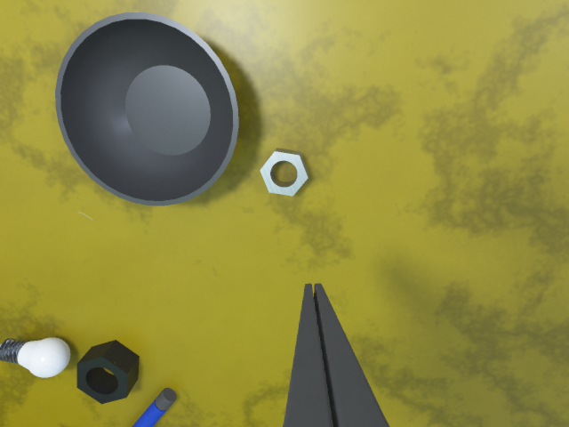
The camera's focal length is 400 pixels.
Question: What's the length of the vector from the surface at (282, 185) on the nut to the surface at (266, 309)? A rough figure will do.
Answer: About 10 cm

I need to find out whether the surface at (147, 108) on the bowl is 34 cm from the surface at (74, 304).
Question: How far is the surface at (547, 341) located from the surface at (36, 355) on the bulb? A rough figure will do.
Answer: About 36 cm

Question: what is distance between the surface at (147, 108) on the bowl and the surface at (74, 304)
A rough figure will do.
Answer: About 16 cm

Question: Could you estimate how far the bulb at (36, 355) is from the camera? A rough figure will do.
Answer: About 29 cm

